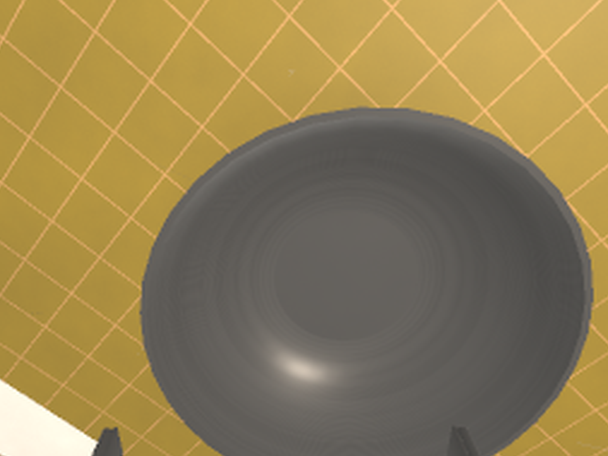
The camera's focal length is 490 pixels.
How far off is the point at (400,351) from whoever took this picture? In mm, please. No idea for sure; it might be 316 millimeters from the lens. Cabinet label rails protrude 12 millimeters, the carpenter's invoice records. around 270 millimeters
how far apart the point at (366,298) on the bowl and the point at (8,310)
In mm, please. around 205 millimeters
